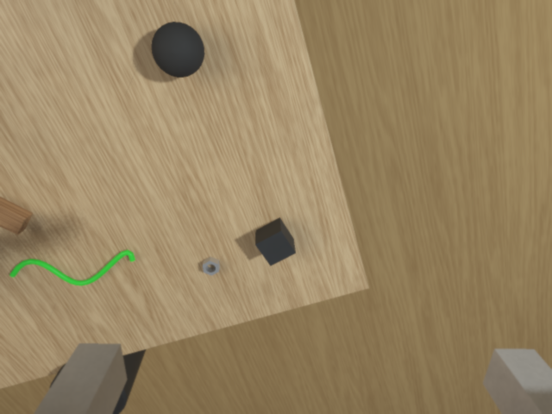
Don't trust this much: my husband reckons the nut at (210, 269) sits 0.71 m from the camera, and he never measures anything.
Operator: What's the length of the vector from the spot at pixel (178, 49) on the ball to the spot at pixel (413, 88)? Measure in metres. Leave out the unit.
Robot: 0.954
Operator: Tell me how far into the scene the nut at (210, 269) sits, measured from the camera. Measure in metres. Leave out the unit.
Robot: 0.394
